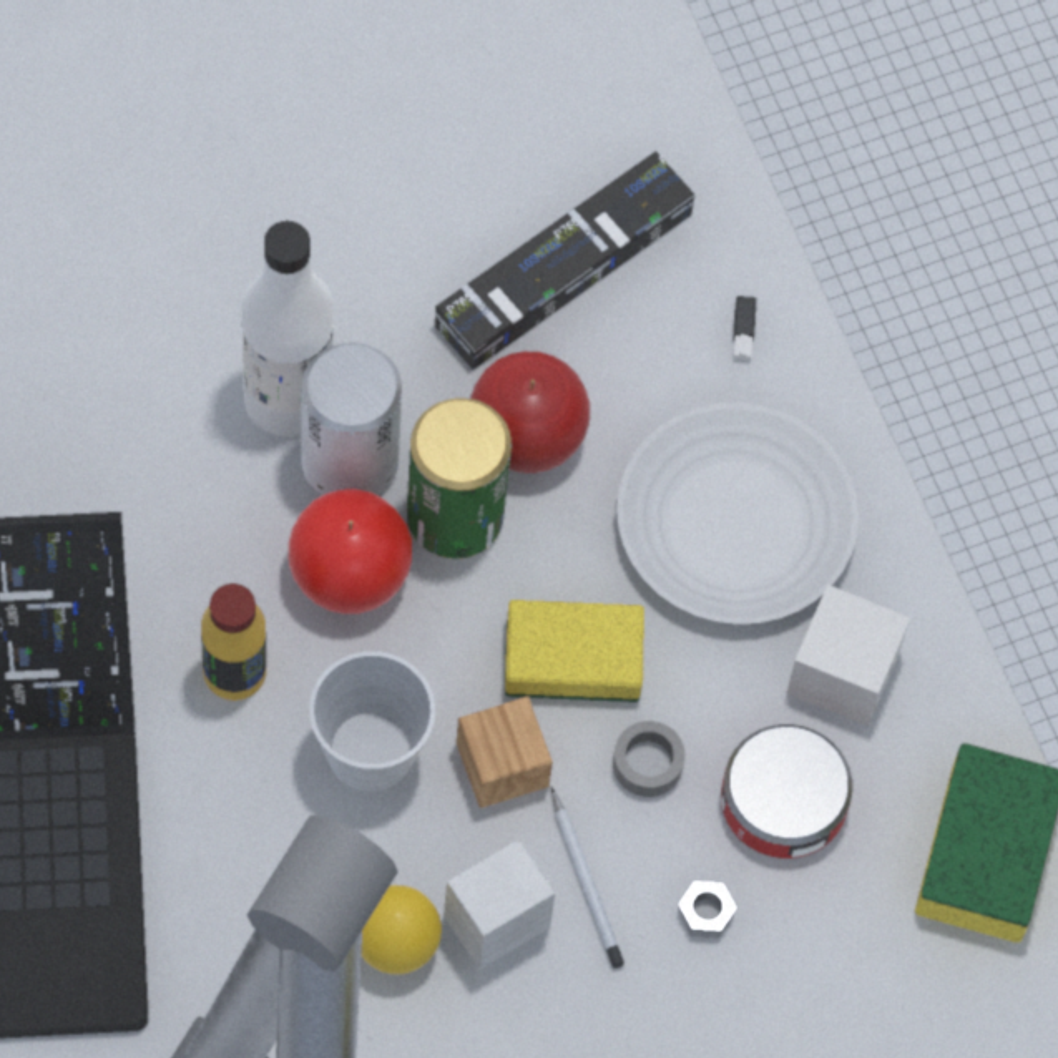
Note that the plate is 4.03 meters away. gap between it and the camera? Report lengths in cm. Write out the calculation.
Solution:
Distance = 403.0 cm (given)
Answer: 403.0 cm
